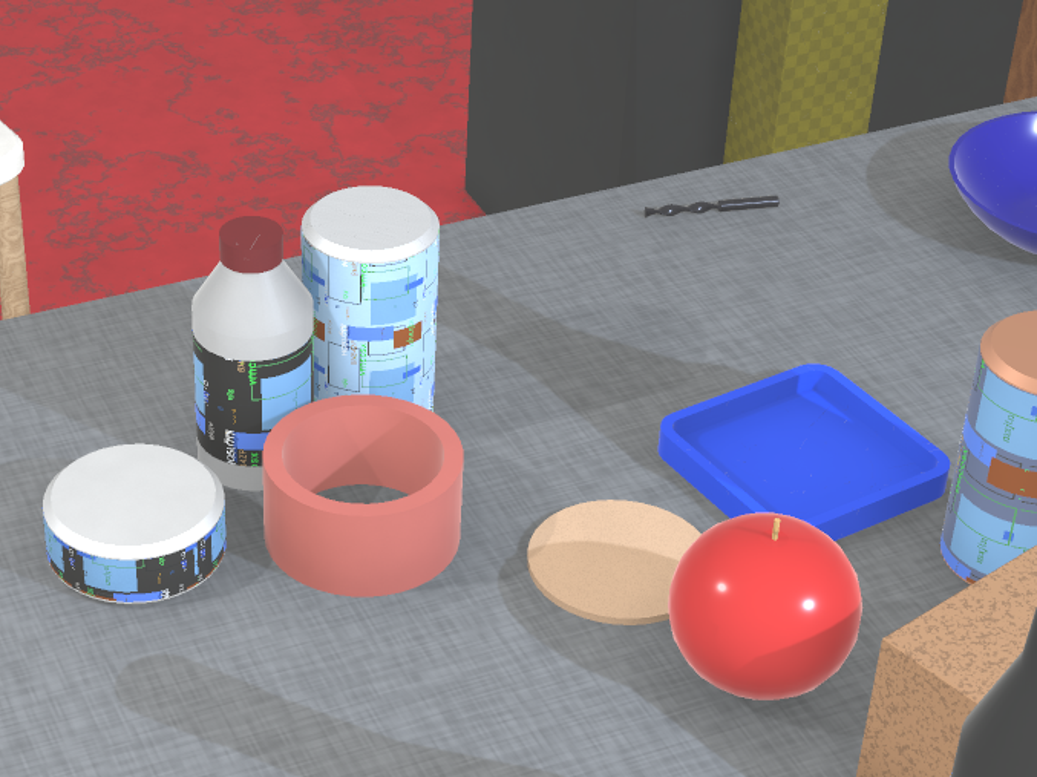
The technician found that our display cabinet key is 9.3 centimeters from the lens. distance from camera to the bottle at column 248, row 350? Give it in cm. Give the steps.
True size ≈ 13.7 cm
Endpoints: (252, 216), (252, 489)
Apparent size = 489 - 216 = 273 px
Focal length ≈ 2420 px
Distance = focal length · true size / apparent size = 2420 · 13.7 / 273 = 121.4 cm
